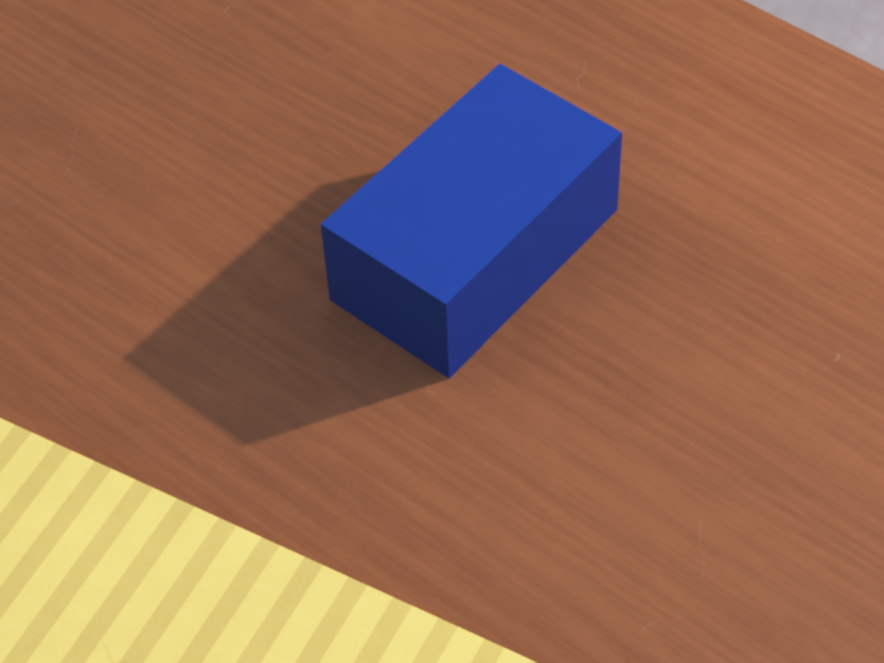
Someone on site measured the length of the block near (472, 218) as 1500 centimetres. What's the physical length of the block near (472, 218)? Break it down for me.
1500 centimetres can't be right, so I'll go by the picture.
Depth: about 41.1 cm
Edges: (364, 322), (578, 108)
Span in the image = sqrt((578 - 364)^2 + (322 - 108)^2) = 303 px
Focal length: about 1960 px
True span = depth * span in the image / focal length = 41.1 * 303 / 1960 = 6.4 cm
